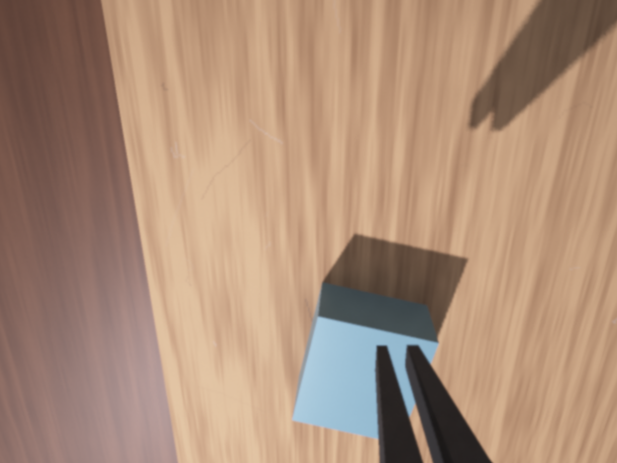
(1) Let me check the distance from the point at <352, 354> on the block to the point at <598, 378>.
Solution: 12.1cm
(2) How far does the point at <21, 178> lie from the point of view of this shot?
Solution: 18.2cm
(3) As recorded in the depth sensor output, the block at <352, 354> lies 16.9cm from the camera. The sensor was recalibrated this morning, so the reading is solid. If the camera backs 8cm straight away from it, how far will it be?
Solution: 24.9cm
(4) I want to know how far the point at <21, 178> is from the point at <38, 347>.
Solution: 9.1cm
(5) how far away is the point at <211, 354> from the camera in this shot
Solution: 21cm
